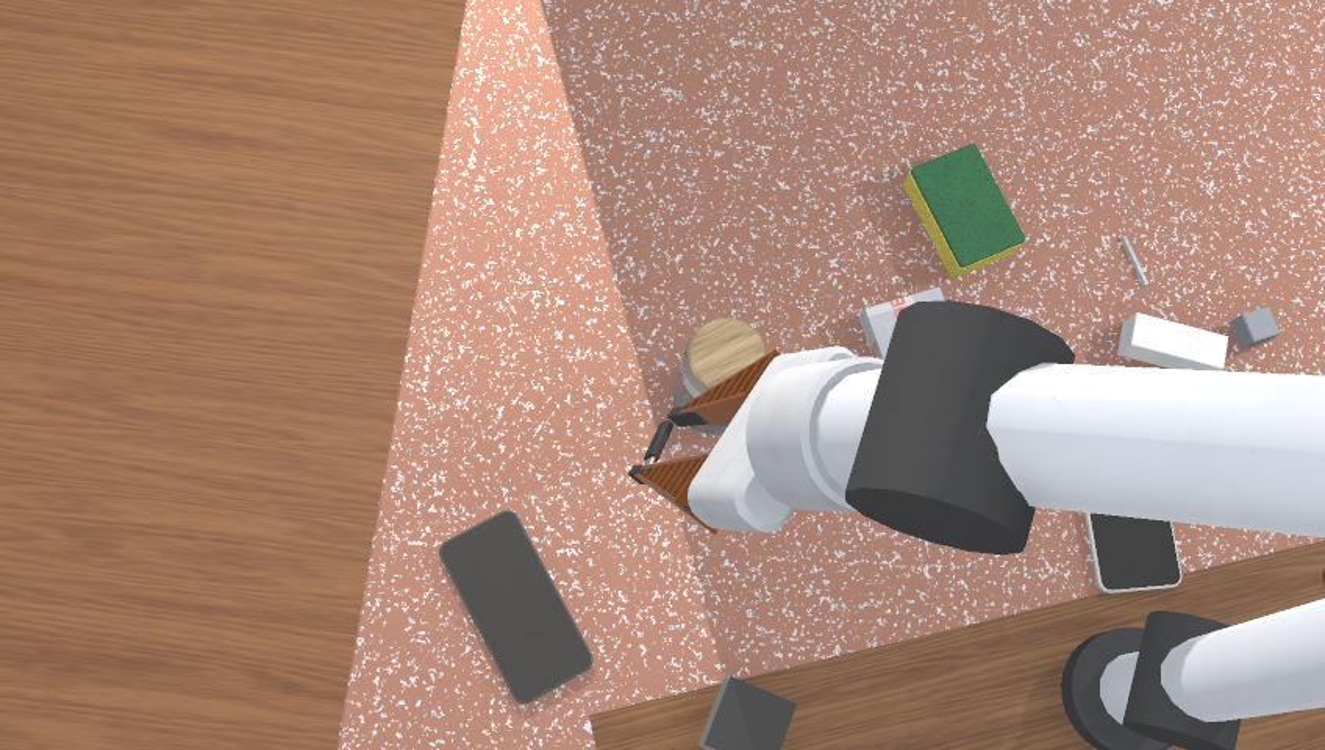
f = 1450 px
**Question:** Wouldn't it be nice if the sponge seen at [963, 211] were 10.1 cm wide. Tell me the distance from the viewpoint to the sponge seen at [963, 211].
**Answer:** 128.5 cm

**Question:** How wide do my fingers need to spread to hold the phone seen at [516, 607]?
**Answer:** 7.3 cm

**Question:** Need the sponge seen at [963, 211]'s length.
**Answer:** 10.5 cm

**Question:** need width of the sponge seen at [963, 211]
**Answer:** 7.4 cm

